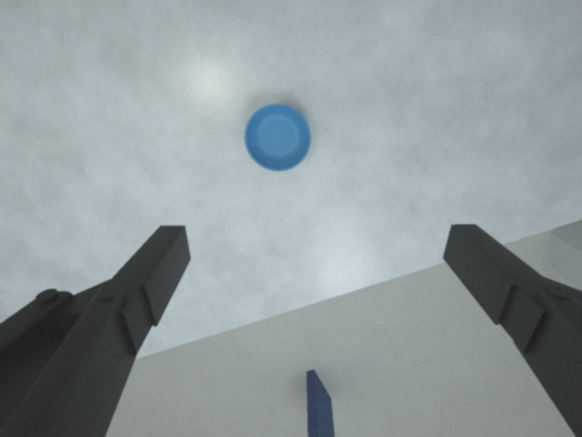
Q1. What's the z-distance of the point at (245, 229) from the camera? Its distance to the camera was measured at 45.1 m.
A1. That 45.1 m doesn't fit this picture. I'd estimate 45.1 cm.

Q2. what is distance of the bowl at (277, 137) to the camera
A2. Roughly 38.6 cm.

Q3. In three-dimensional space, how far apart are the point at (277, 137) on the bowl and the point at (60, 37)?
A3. My estimate is 26.7 cm.

